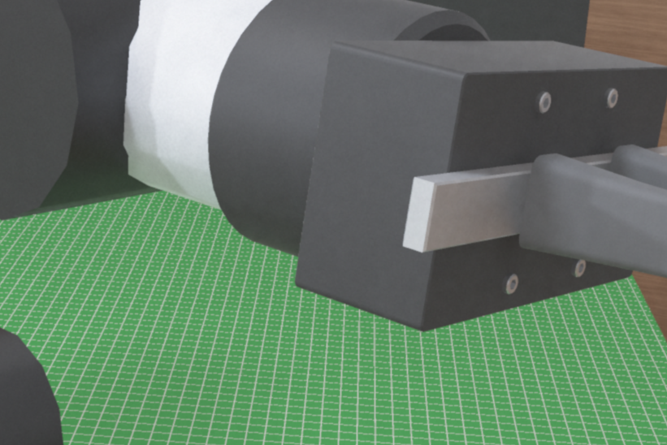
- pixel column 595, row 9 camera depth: 3014 millimeters.
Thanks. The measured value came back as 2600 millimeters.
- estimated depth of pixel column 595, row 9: 2600 millimeters.
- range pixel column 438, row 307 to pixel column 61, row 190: 110 millimeters.
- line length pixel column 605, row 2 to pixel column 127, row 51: 2302 millimeters.
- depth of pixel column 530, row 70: 311 millimeters.
